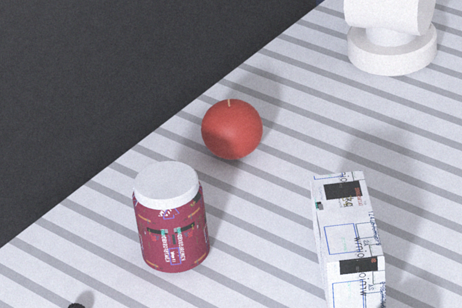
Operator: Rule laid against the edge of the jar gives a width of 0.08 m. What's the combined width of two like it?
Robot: 0.16 m
